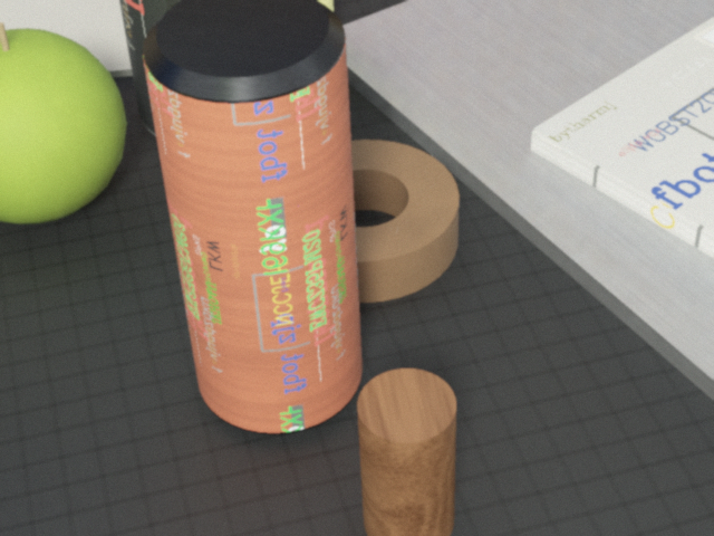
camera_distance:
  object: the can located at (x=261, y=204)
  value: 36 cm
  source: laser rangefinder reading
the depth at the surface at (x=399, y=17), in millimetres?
587mm
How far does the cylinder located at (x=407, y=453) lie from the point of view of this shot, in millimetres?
361mm
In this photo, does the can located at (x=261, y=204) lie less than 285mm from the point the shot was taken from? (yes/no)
No
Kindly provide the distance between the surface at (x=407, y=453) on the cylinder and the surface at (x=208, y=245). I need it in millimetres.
78mm
